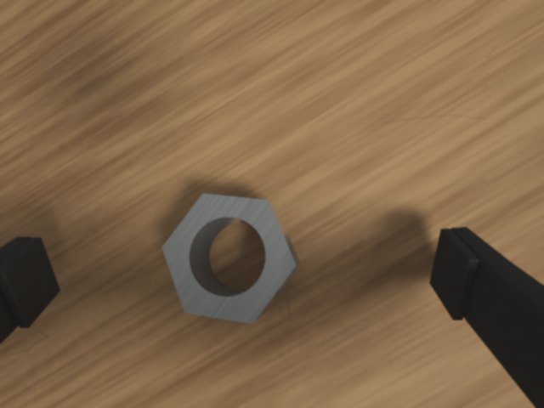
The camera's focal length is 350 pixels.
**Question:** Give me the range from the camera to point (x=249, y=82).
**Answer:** Depth: 11.6 cm.

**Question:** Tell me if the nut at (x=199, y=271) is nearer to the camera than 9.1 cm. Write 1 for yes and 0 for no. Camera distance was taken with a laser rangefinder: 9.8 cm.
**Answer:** 0

